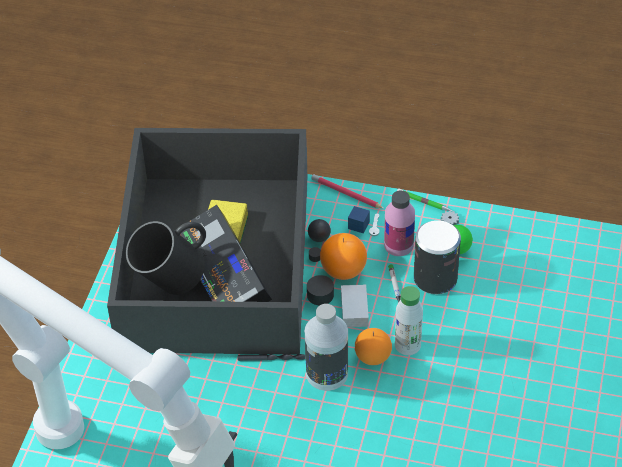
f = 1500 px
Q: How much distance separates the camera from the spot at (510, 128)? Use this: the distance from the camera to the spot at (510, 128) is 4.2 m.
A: 4.2 m
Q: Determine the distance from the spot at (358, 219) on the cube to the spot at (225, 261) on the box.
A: roughly 0.3 m
